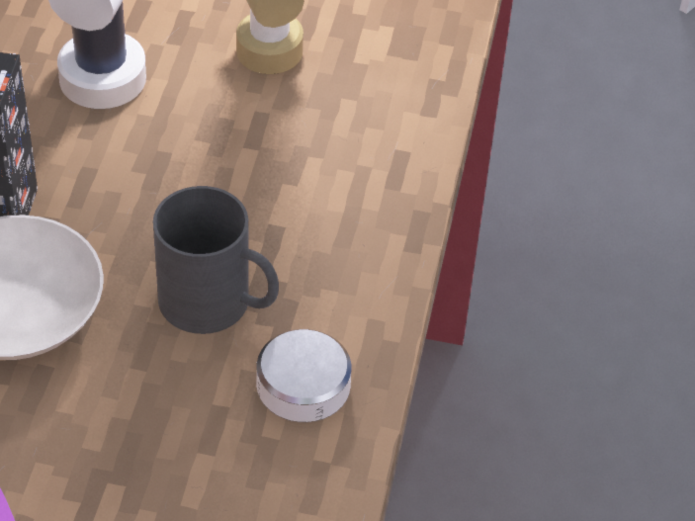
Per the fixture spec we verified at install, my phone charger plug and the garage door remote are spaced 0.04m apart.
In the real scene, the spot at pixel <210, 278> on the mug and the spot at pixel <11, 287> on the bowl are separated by 0.21m, point to point.
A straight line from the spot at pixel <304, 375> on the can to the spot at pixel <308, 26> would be 0.5m long.
